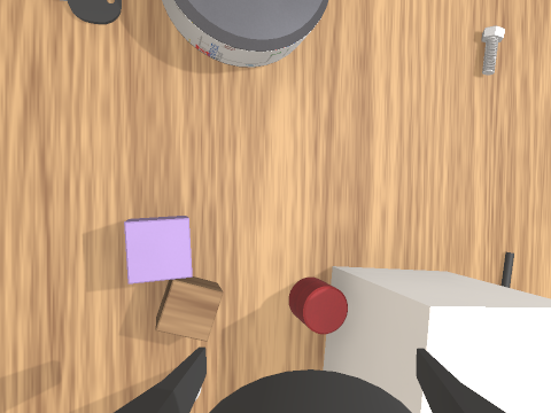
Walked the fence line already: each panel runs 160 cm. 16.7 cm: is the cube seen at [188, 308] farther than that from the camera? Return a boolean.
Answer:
True
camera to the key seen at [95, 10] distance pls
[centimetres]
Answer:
20.9
